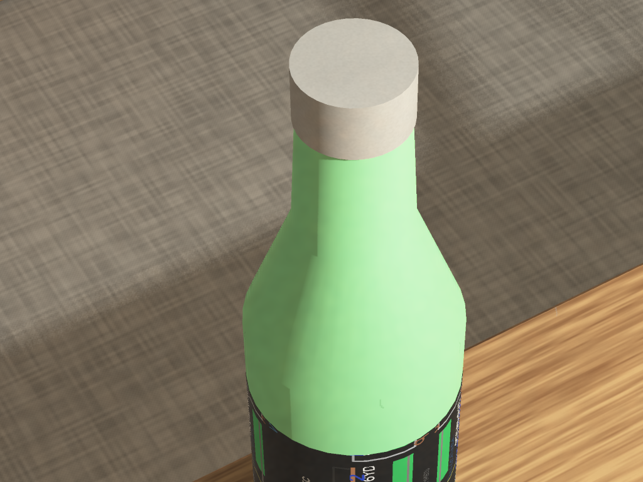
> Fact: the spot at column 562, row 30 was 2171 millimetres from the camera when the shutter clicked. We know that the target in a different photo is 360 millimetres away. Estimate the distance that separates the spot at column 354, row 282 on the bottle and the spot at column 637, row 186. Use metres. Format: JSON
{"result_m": 1.438}
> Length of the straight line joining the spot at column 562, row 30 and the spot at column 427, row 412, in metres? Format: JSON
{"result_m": 1.562}
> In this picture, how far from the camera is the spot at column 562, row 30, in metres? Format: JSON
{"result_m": 2.171}
